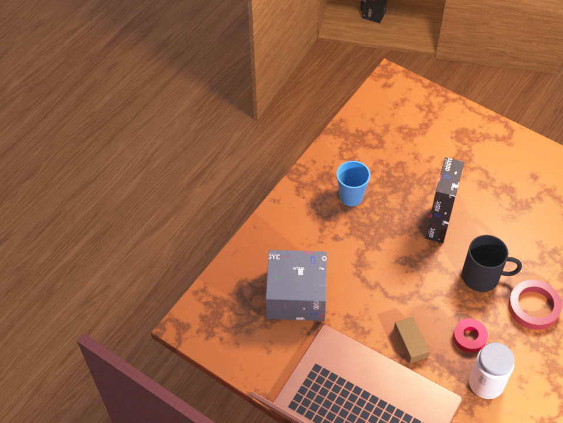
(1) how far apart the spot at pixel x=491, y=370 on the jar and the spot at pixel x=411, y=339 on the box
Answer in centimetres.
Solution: 20 centimeters
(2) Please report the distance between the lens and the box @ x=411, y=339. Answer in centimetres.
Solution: 195 centimeters
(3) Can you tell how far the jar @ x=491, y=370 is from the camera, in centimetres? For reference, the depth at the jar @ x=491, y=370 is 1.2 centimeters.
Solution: Roughly 181 centimeters. The 1.2 centimeters figure must have the wrong number or unit.
